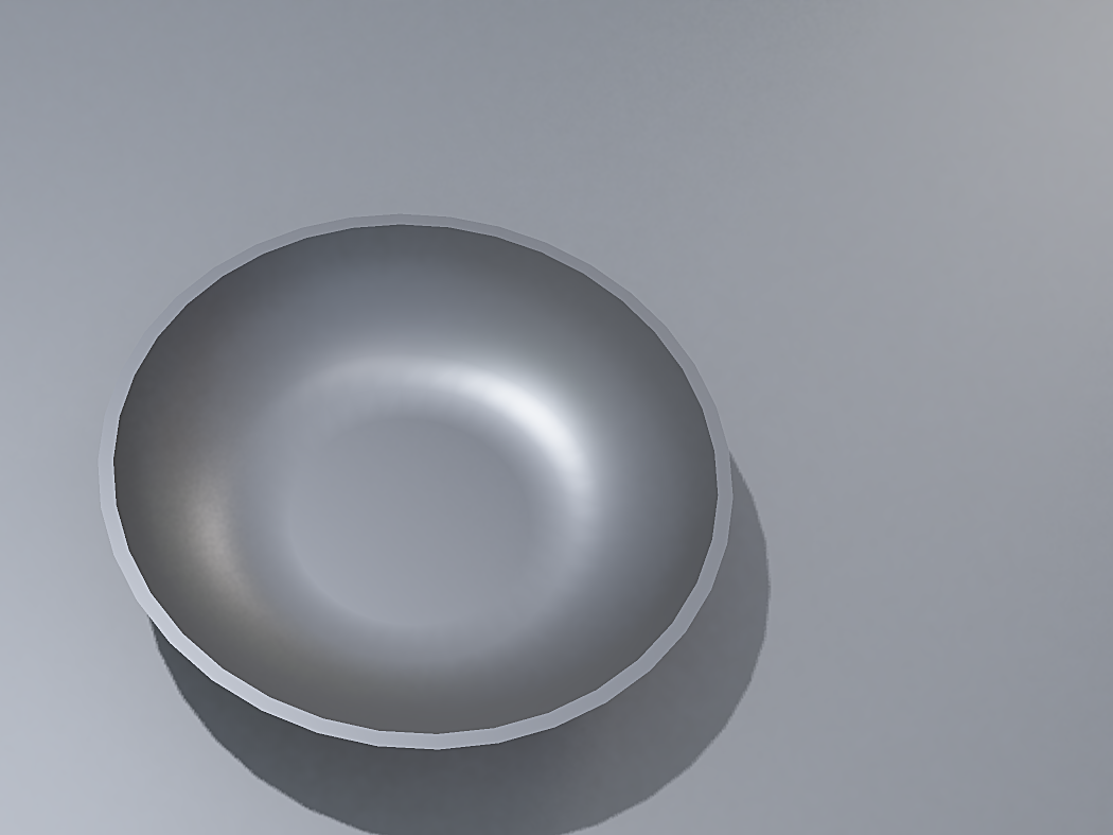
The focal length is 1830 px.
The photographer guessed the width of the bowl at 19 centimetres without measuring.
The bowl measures 13 centimetres across.
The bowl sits 39 centimetres from the camera.
